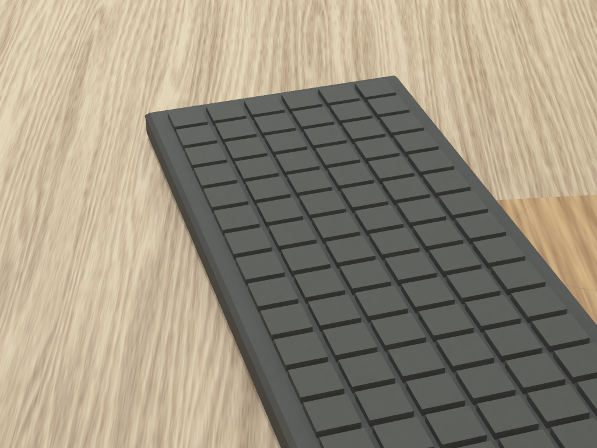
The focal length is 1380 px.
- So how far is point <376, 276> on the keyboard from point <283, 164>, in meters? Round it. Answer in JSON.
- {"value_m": 0.1}
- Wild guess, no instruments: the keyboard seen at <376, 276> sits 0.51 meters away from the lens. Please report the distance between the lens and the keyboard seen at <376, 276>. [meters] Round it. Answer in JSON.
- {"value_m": 0.55}
